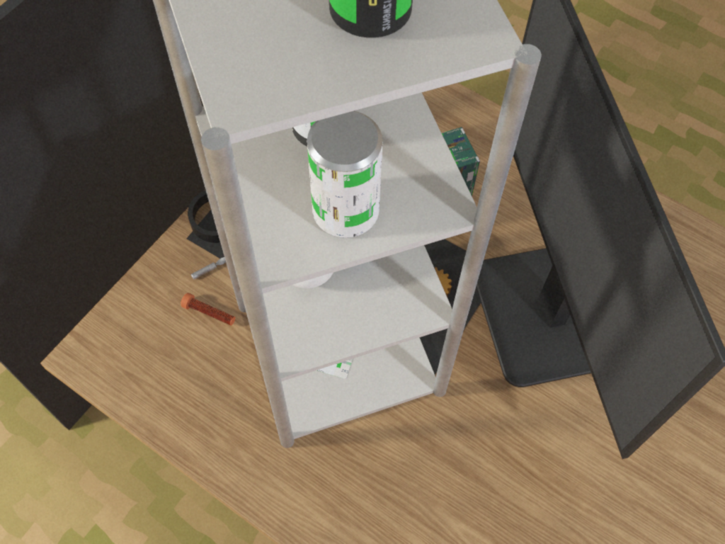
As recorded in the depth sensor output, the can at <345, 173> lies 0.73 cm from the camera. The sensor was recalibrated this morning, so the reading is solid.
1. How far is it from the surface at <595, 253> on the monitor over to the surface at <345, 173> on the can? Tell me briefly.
0.447 meters
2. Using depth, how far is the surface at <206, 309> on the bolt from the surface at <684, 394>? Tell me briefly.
It's about 0.725 meters.
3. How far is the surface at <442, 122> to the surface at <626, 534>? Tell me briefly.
About 0.745 meters, straight-line.
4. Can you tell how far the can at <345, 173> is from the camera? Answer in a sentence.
About 0.73 meters, going by the photo. Is 0.73 cm a typo?
